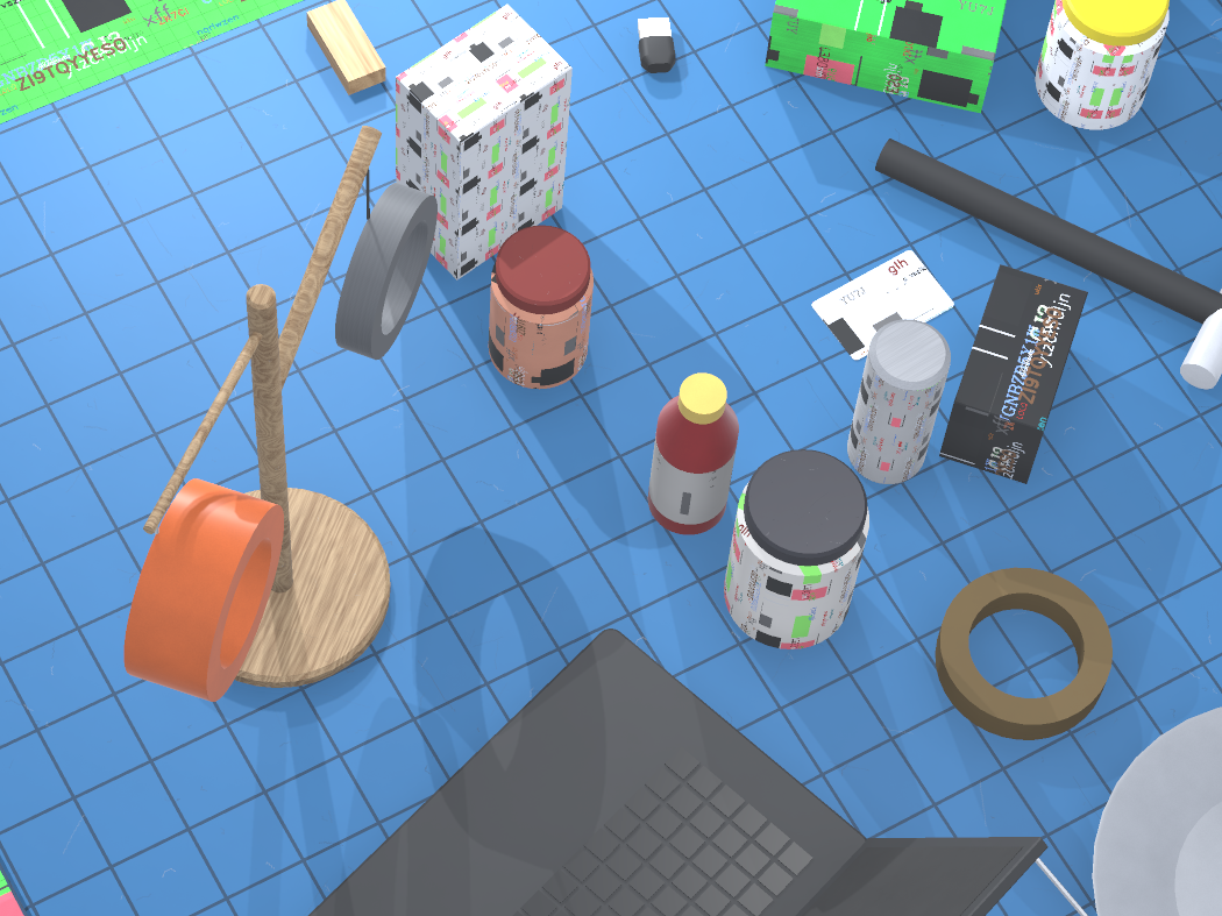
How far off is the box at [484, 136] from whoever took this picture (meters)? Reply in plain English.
It's roughly 2.26 m from the lens.
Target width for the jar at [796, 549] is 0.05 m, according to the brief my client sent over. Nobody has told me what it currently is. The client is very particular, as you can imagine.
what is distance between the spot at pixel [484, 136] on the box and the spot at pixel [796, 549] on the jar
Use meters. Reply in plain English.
I'd say 0.35 m.
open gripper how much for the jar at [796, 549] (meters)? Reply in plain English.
Looks like 0.08 m.
